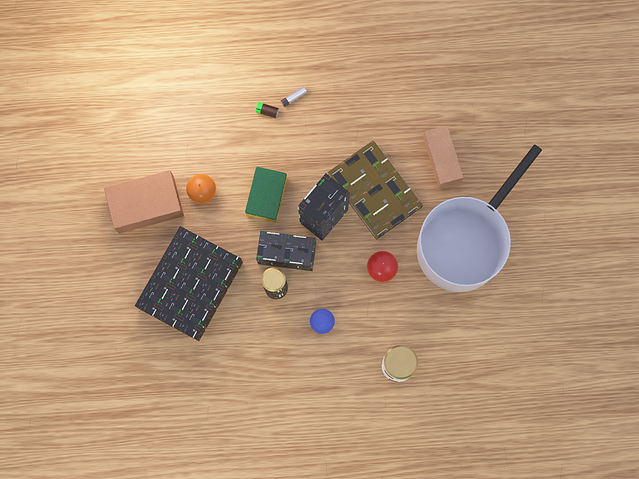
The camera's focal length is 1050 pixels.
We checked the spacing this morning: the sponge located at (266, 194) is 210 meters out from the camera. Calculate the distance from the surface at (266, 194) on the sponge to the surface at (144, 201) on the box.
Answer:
0.28 meters
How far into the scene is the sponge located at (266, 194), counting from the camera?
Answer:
It looks closer to 2.41 meters, so I'd double-check that 210 meters.
